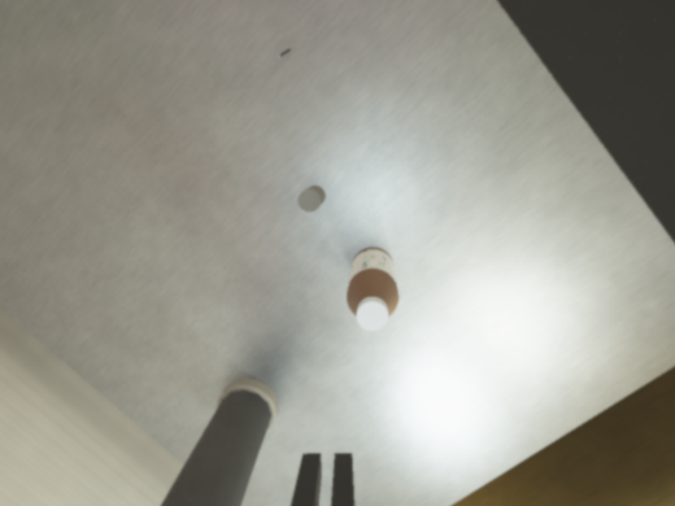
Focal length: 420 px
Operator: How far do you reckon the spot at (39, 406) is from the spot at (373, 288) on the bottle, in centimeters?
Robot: 55.7cm.
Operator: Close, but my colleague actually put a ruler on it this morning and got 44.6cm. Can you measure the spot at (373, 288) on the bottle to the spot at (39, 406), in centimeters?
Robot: 44.6cm.
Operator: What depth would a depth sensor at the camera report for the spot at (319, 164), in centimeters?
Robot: 42.1cm.
